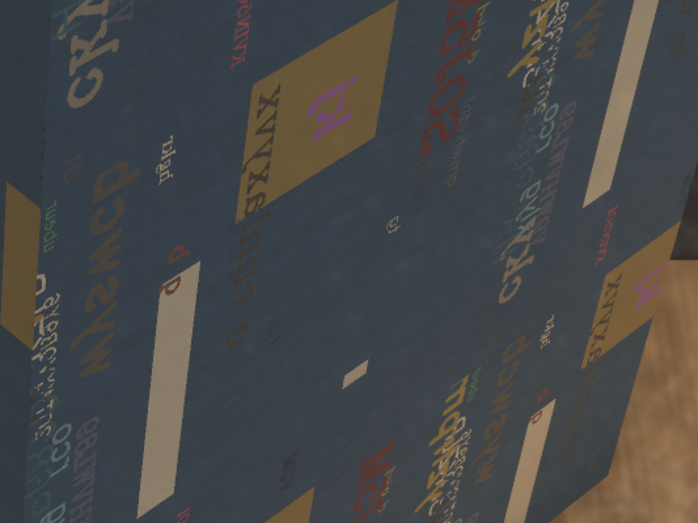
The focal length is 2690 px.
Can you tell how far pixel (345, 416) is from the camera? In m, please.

0.527

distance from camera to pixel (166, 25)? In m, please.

0.399

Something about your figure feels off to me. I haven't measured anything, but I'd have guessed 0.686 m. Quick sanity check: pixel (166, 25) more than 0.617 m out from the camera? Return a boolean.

False

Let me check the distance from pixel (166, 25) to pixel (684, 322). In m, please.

0.333

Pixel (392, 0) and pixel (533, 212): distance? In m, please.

0.103

